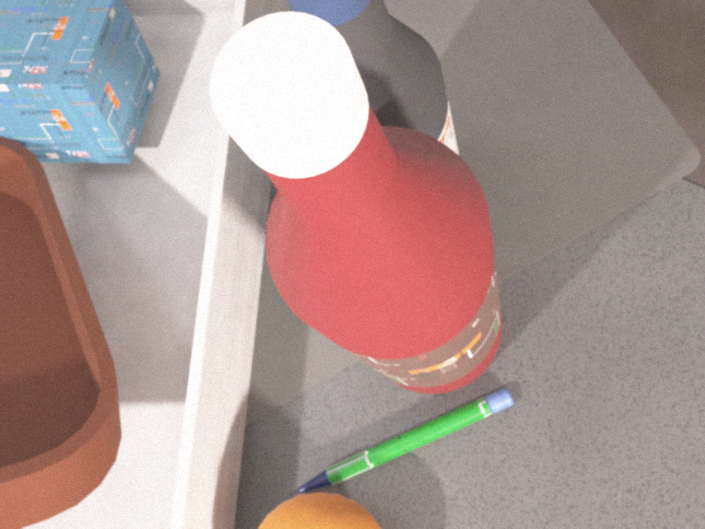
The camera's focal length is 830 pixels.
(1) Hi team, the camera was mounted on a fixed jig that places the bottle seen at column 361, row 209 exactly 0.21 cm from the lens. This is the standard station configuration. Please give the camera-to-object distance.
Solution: Roughly 0.209 m. The 0.21 cm figure must have the wrong number or unit.
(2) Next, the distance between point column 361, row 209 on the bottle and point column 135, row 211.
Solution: Approximately 0.323 m.
